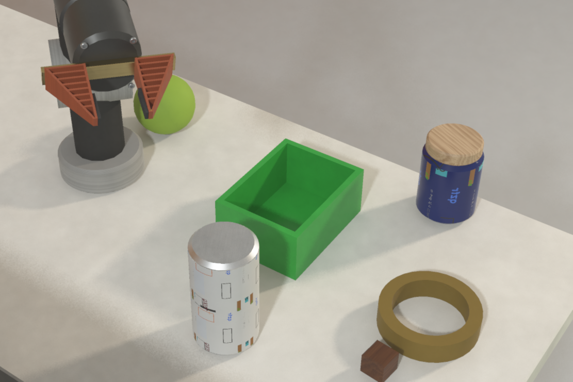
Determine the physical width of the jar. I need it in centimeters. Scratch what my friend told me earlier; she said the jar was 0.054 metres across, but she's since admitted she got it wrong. Something like 6.6 cm.
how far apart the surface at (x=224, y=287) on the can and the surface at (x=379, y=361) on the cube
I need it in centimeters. My estimate is 16.2 cm.
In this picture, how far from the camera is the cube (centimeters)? 92.2 cm, roughly.
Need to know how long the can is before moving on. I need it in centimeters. Roughly 13.2 cm.
